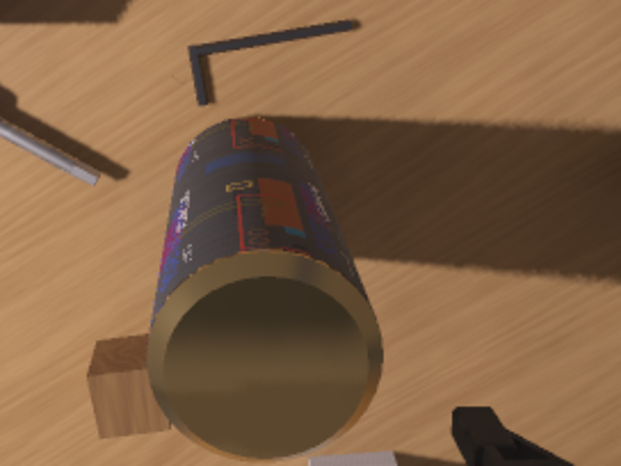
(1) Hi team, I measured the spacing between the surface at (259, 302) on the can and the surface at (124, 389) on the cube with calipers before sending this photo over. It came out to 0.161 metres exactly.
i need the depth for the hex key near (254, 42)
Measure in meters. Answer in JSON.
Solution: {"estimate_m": 0.314}
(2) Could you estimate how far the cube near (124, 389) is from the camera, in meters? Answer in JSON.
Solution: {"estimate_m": 0.334}
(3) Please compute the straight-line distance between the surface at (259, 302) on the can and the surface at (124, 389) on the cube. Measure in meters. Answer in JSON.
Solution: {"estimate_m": 0.161}
